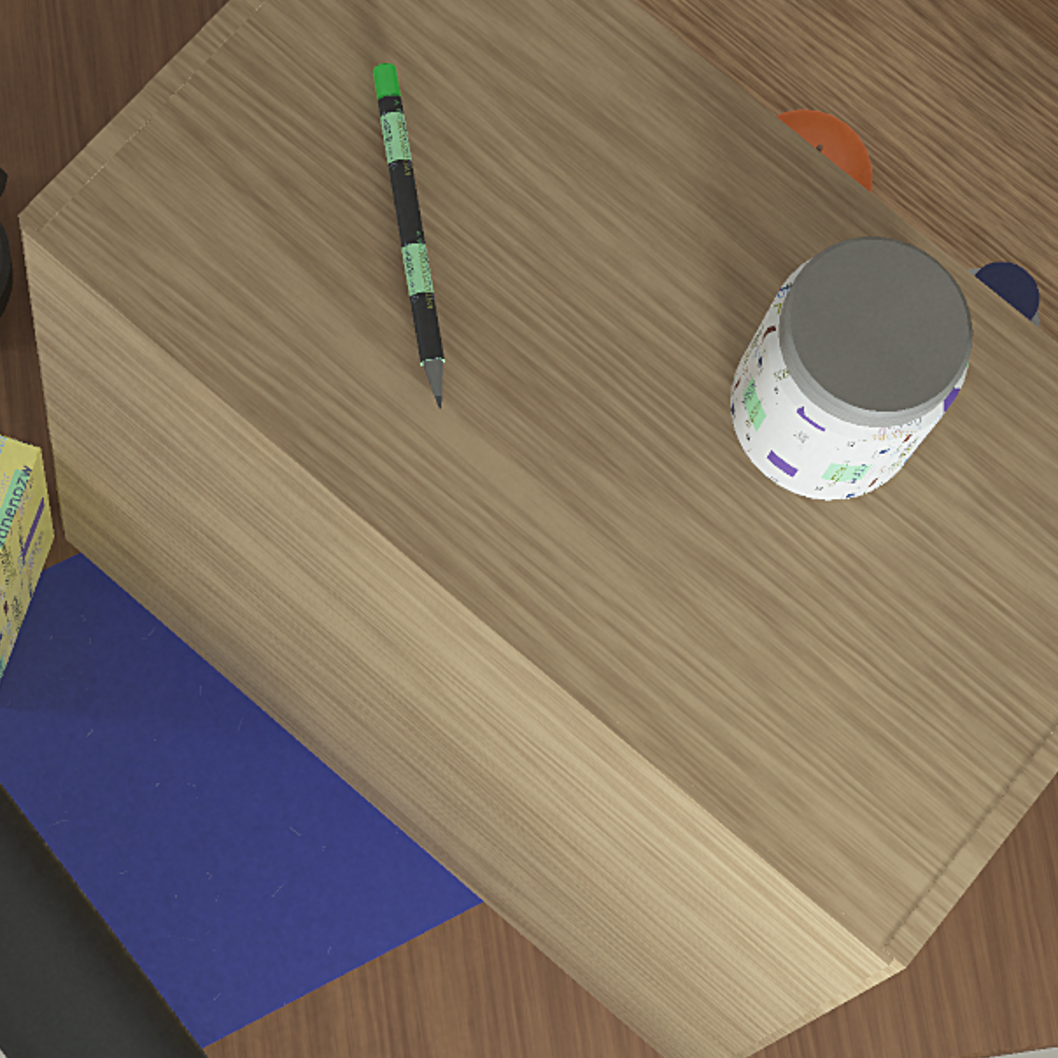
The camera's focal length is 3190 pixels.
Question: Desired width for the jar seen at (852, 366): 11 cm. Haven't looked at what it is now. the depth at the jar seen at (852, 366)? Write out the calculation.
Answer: True size: about 7.2 cm
Endpoints: (772, 308), (931, 428)
Size in the image = sqrt((931 - 772)^2 + (428 - 308)^2) = 199 px
Depth = focal length * true size / size in the image = 3190 * 7.2 / 199 = 115.4 cm
